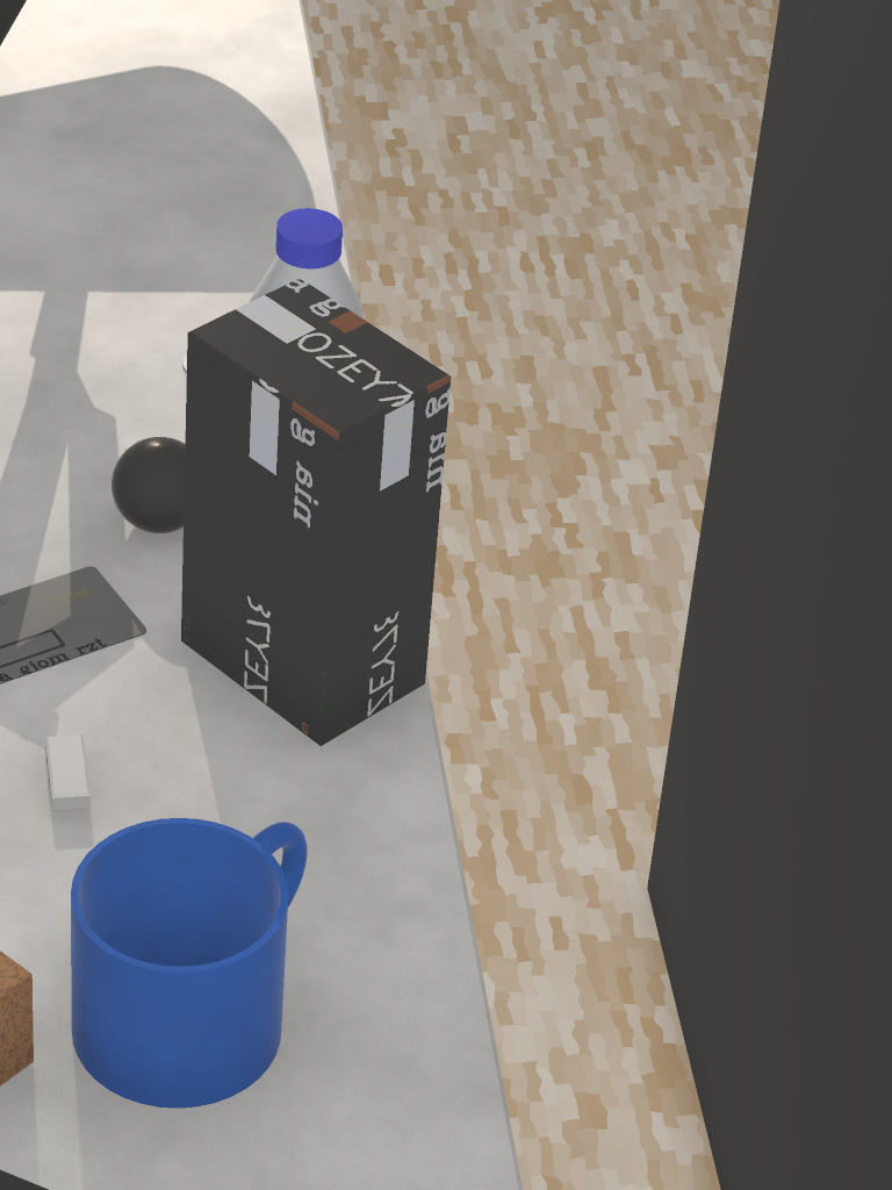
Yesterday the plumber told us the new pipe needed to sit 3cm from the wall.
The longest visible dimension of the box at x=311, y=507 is 20cm.
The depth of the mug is 133cm.
